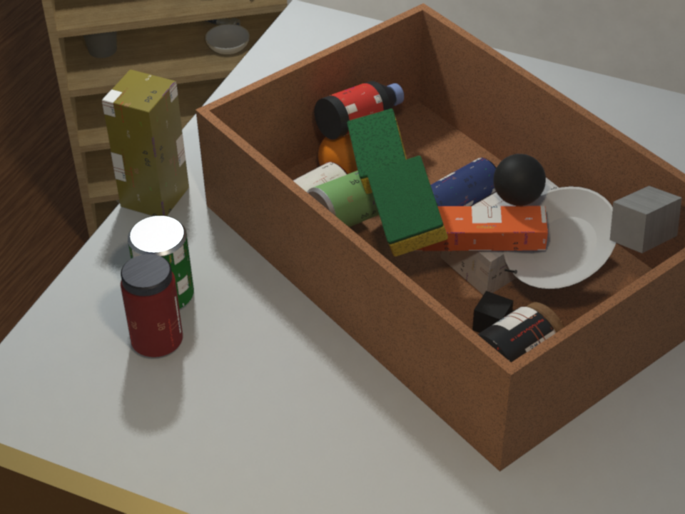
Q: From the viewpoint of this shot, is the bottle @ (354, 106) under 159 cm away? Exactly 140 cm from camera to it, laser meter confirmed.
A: yes
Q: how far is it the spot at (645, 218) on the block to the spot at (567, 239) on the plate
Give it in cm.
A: 11 cm
